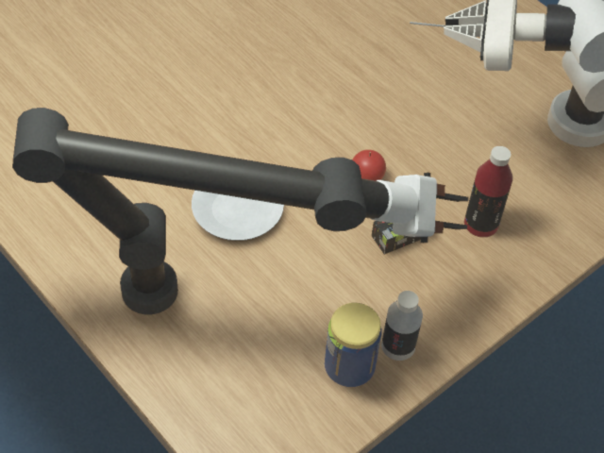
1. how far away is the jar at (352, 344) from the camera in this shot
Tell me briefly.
Approximately 5 feet.
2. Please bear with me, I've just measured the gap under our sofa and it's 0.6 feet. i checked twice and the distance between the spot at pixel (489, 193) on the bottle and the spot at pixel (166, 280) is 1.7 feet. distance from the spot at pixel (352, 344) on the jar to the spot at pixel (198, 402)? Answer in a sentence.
I get 0.8 feet.
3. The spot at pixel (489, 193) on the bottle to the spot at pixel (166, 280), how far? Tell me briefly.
Based on your figure, 1.7 feet.
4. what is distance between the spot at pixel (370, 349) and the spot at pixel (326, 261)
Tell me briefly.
0.8 feet
